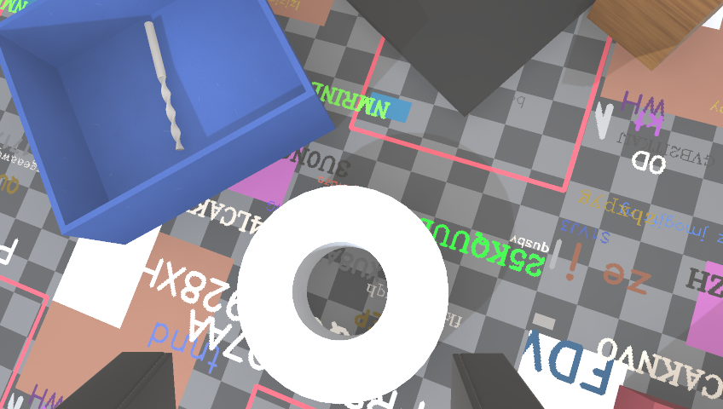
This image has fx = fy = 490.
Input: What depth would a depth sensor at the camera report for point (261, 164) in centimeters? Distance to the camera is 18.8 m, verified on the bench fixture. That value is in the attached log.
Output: That 18.8 m doesn't fit this picture. I'd estimate 18.8 cm.
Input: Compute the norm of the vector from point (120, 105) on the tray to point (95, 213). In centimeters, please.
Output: approx 6.2 cm
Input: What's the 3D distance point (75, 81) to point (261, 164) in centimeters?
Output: My estimate is 9.4 cm.
